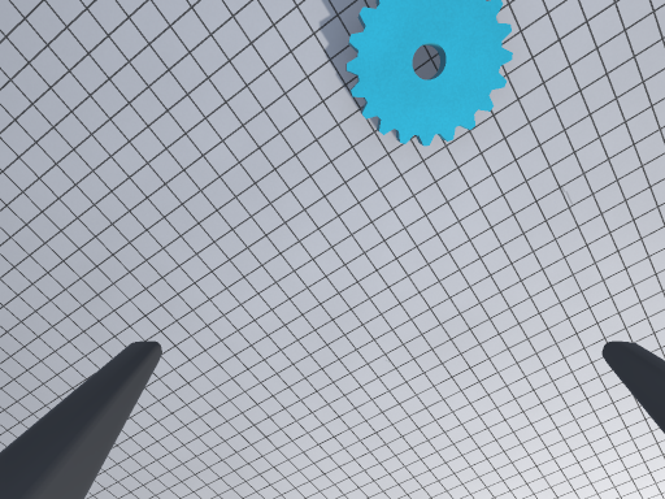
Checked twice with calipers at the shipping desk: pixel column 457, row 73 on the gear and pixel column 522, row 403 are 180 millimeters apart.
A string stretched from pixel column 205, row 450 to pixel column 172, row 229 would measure 140 millimeters.
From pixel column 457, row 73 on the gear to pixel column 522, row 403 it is 180 millimeters.
